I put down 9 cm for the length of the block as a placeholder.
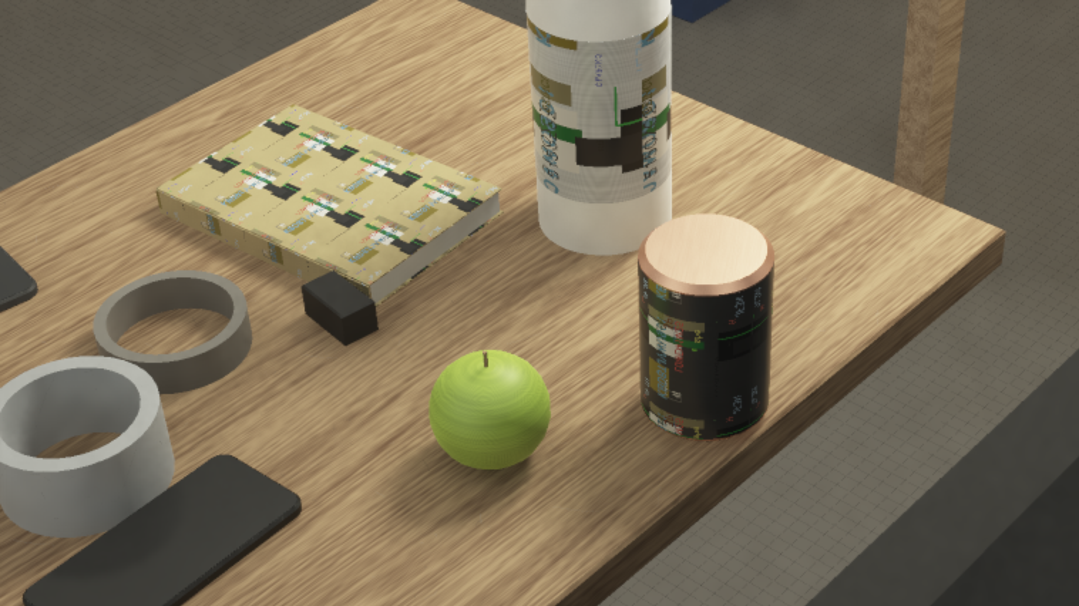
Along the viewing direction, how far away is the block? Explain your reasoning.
Real size ≈ 5.1 cm
Opposite edges: (308, 282), (371, 333)
Size in the image = √((371 - 308)² + (333 - 282)²) = 81 px
Focal length ≈ 1820 px
Distance from the camera = focal length · real size / size in the image = 1820 · 5.1 / 81 = 114.6 cm
